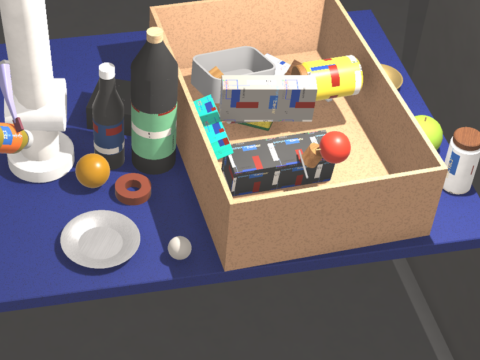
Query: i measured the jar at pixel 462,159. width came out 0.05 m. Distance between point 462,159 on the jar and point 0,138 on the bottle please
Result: 0.76 m.
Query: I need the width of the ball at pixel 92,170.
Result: 0.06 m.
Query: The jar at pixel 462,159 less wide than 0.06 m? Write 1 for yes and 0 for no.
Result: 1
